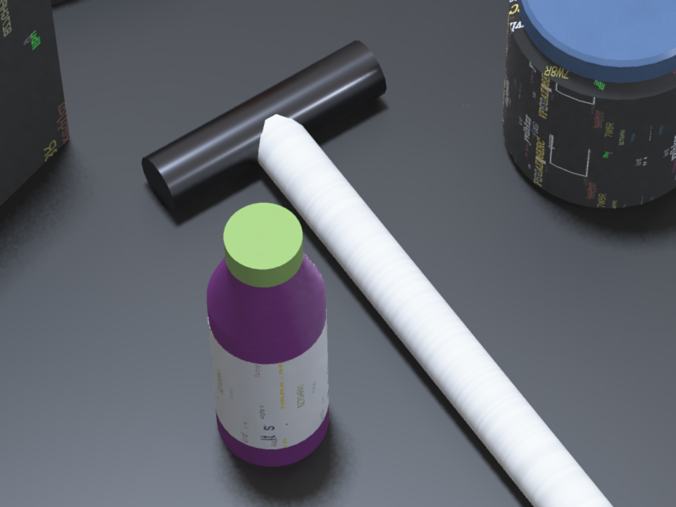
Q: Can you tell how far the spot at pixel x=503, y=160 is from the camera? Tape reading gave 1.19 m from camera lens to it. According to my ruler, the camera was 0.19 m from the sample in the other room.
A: 1.19 m
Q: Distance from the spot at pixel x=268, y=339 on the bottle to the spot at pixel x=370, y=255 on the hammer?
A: 0.1 m
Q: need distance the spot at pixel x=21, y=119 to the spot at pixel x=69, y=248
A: 0.05 m
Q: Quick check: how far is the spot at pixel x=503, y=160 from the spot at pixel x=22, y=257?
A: 0.18 m
